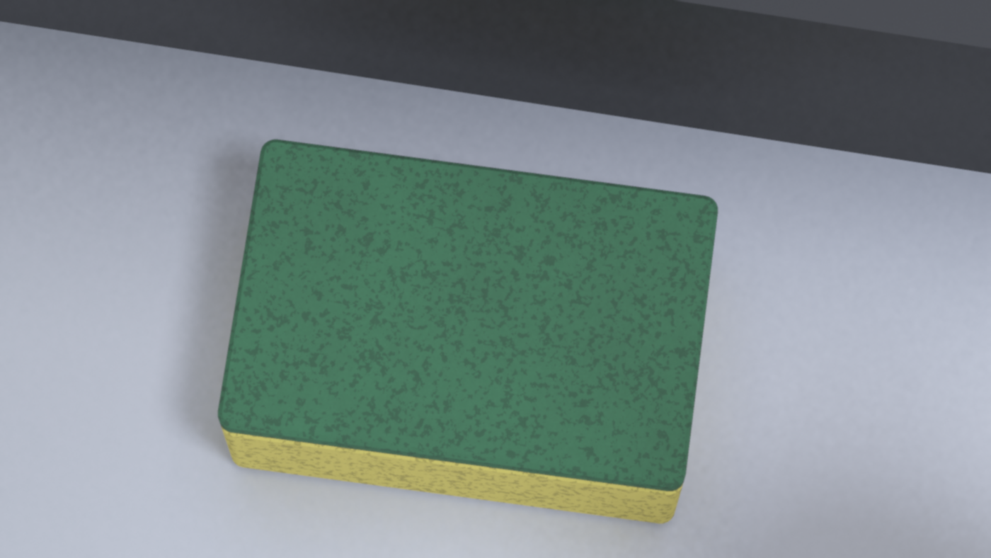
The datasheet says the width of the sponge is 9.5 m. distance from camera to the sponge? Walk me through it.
9.5 m can't be right, so I'll go by the picture.
Actual size: about 9.5 cm
Edge pixels: (236, 300), (699, 361)
Size in the image = sqrt((699 - 236)^2 + (361 - 300)^2) = 467 px
Focal length: about 3190 px
Distance from the camera = focal length * actual size / size in the image = 3190 * 9.5 / 467 = 64.9 cm
